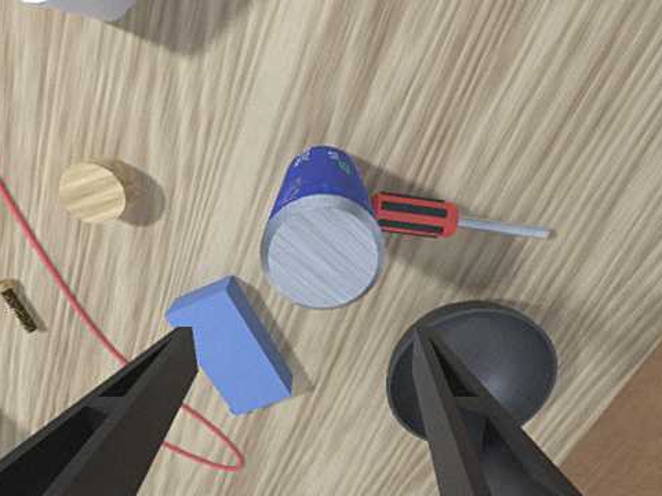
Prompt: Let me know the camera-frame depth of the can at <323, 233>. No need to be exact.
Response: roughly 16 centimetres

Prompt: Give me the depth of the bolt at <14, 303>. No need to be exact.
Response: roughly 32 centimetres

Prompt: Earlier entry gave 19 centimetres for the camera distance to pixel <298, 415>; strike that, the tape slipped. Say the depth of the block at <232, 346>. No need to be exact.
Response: roughly 31 centimetres

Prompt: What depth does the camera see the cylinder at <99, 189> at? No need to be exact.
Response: roughly 27 centimetres

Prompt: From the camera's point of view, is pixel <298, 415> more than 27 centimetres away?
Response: yes

